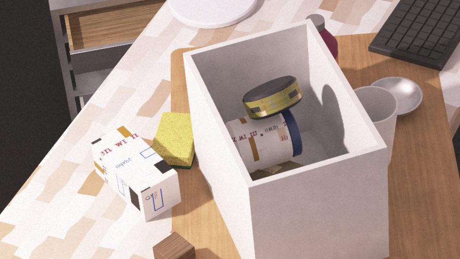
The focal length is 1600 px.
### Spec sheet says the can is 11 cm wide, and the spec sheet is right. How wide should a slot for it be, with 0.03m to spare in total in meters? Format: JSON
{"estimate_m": 0.14}

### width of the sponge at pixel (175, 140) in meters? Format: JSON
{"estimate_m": 0.08}

